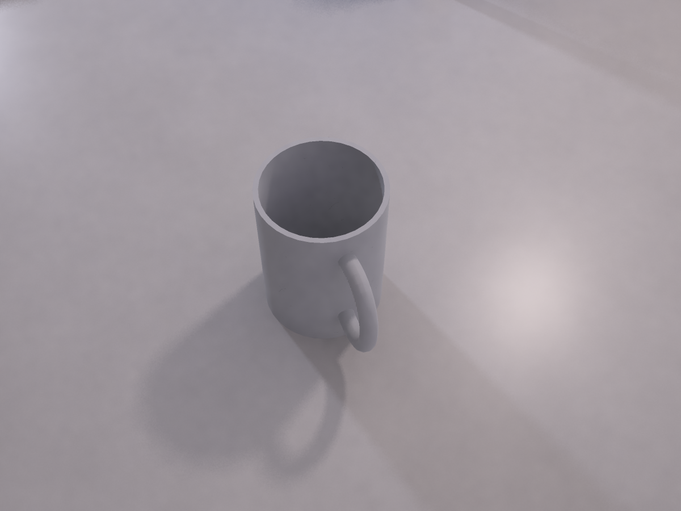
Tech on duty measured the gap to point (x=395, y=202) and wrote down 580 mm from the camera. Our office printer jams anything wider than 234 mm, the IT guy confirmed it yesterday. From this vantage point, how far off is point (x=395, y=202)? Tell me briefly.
The camera is 580 mm from point (x=395, y=202).
